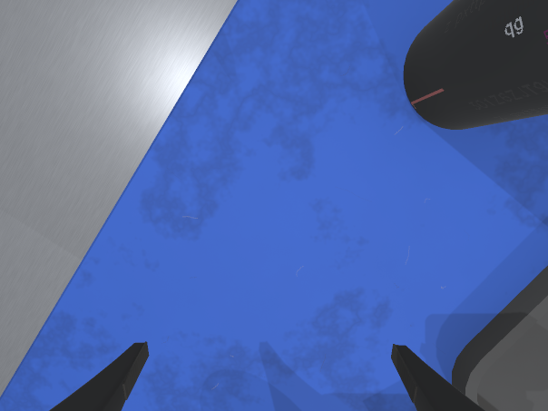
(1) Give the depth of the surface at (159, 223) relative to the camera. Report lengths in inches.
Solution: 7.6 in
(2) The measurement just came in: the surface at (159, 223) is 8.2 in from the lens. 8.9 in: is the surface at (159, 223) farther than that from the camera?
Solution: No
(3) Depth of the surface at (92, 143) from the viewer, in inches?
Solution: 38.6 in
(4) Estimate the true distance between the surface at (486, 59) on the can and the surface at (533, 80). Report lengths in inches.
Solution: 0.7 in
